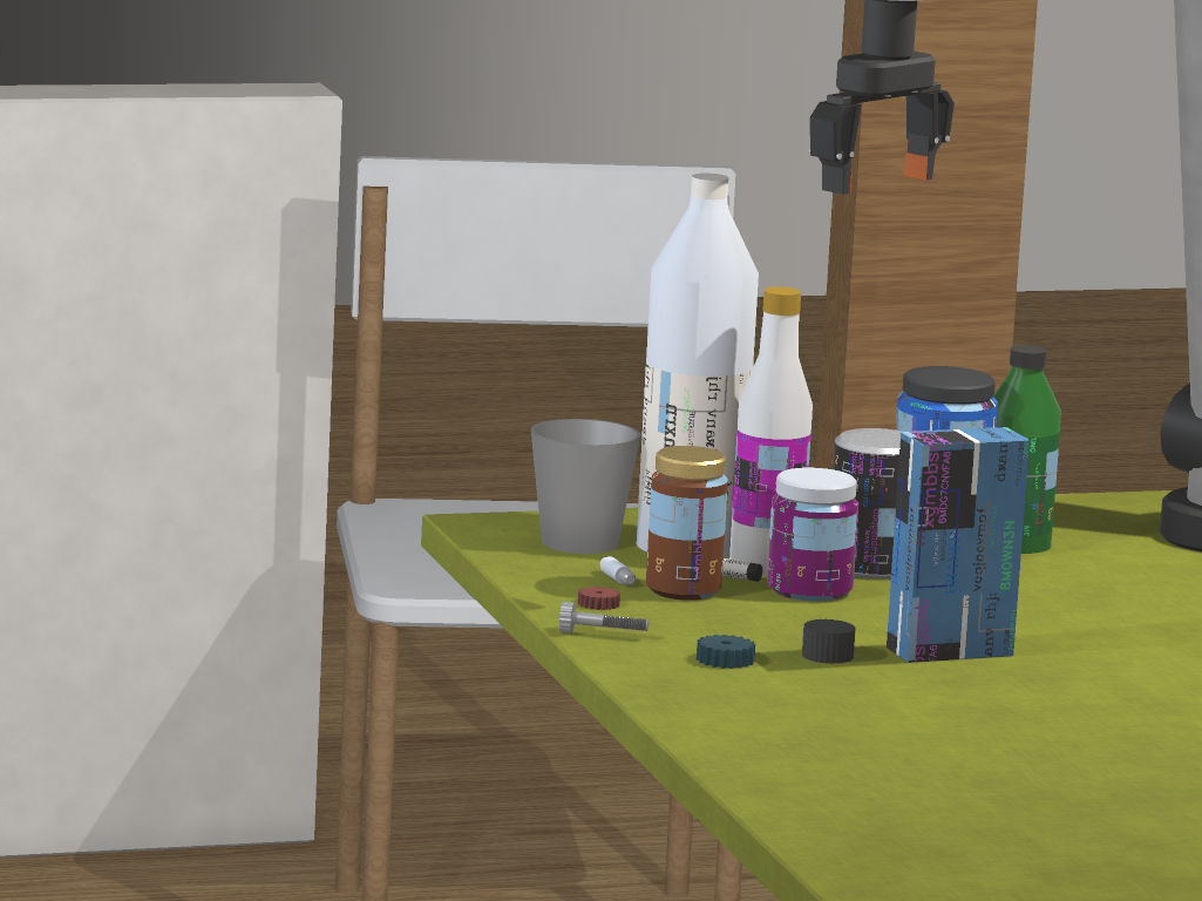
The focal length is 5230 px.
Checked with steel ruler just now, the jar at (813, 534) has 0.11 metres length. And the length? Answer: 0.11 metres
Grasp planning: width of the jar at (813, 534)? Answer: 0.07 metres
